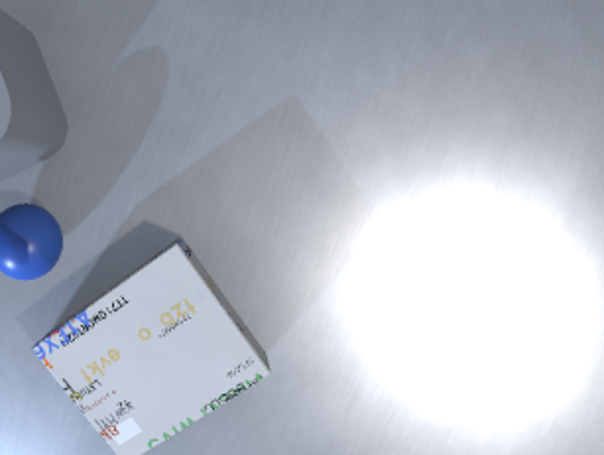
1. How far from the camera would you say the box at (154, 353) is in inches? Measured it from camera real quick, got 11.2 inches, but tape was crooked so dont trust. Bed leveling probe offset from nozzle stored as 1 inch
10.5
